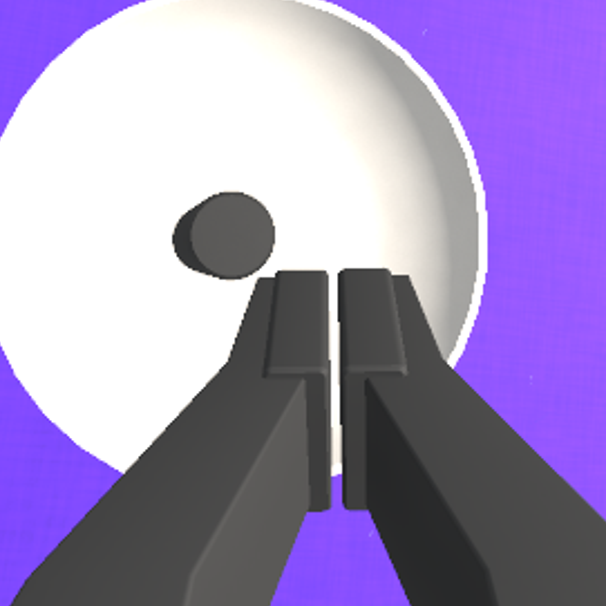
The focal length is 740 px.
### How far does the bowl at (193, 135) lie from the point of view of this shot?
about 26.5 cm

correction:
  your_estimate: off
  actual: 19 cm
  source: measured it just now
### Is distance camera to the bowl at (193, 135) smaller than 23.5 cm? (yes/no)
yes

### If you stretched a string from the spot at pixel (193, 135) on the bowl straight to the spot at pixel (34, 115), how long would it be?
about 4.2 cm

